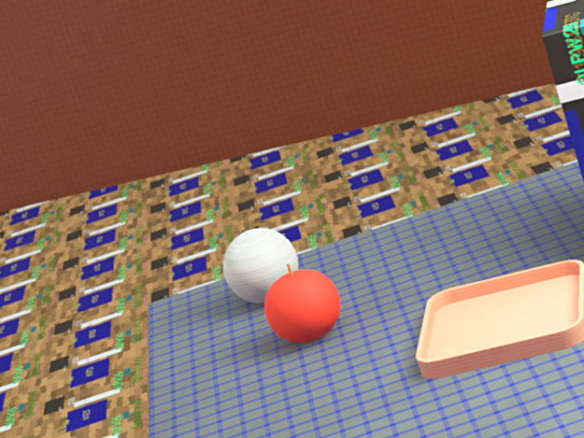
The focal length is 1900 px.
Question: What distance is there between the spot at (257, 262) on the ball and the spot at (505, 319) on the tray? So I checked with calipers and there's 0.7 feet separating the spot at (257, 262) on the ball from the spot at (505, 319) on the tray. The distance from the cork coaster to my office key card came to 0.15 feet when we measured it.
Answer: I get 0.7 feet.

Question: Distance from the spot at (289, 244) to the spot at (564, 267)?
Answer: 0.7 feet

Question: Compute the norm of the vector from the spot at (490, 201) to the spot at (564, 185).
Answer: I get 0.2 feet.

